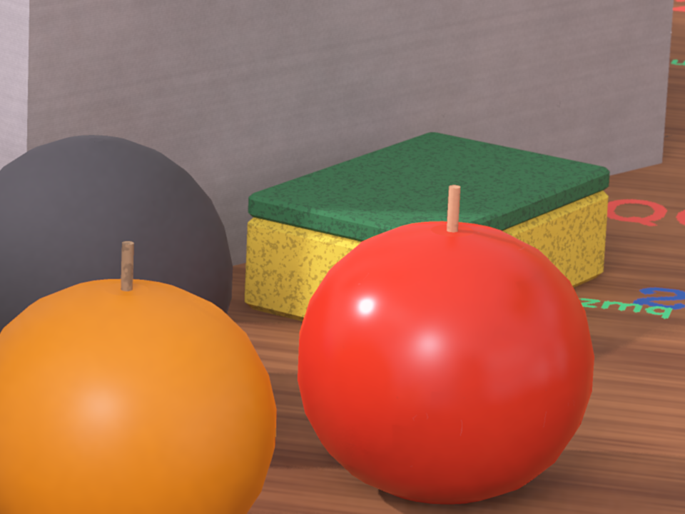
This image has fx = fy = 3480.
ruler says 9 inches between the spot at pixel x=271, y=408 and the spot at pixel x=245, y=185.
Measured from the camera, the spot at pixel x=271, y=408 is 28.9 inches away.
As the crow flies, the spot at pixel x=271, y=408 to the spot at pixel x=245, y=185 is 9 inches.
